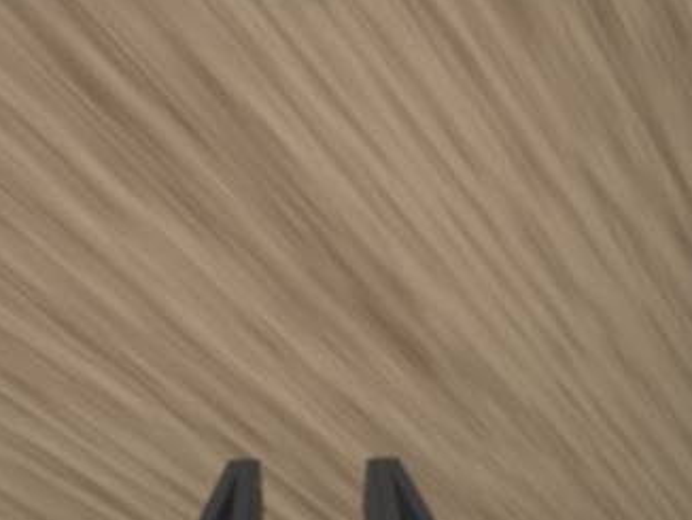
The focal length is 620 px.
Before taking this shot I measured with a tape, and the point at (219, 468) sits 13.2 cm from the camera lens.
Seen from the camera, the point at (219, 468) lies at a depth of 13.2 cm.
